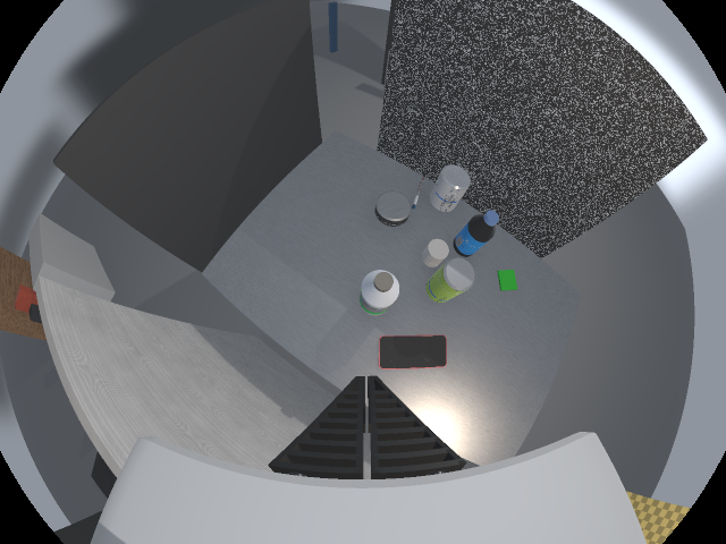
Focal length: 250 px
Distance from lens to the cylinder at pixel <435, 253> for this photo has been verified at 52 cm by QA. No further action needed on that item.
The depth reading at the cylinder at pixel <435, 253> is 52 cm.
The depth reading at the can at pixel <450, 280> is 43 cm.
